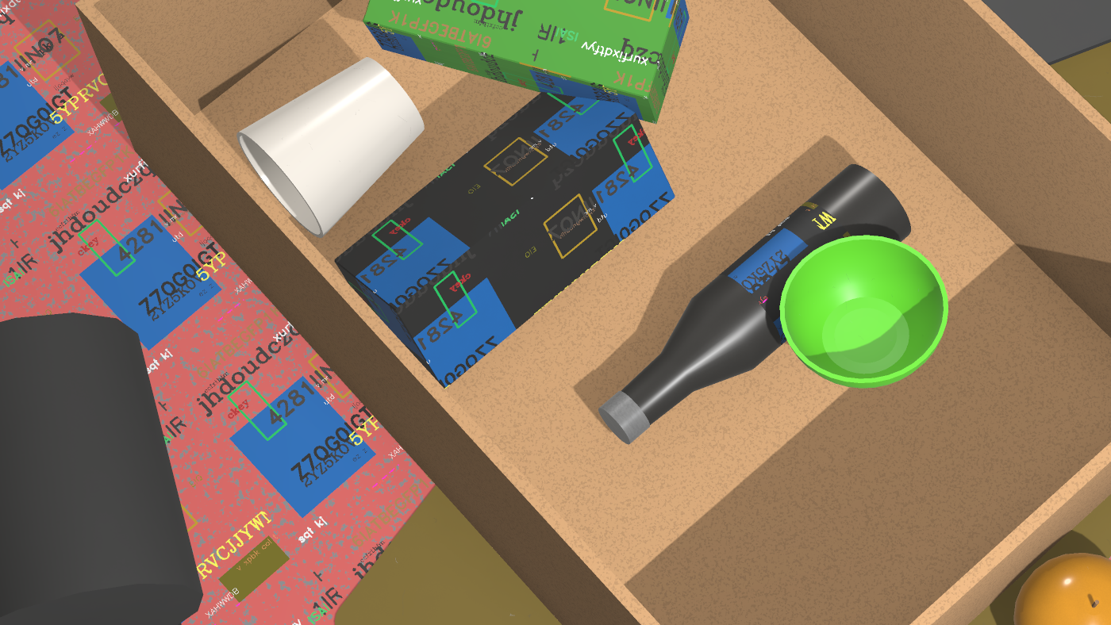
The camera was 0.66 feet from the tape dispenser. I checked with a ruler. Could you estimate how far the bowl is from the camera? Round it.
approximately 5 feet
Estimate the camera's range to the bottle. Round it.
approximately 5 feet
